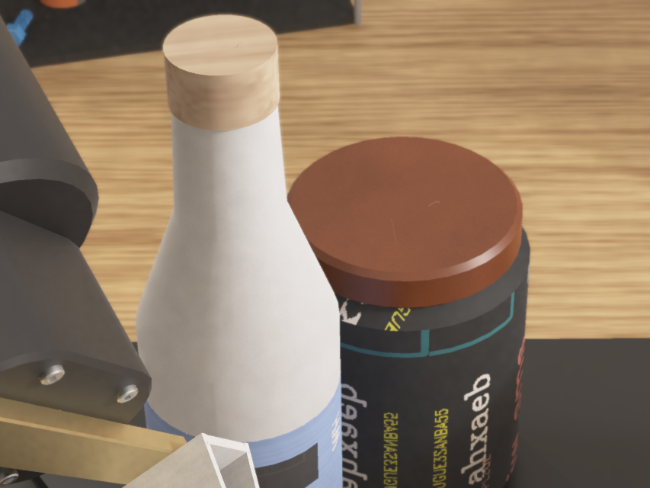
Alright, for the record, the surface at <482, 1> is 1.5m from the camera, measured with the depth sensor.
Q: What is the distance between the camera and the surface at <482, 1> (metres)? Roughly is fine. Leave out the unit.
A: 1.5
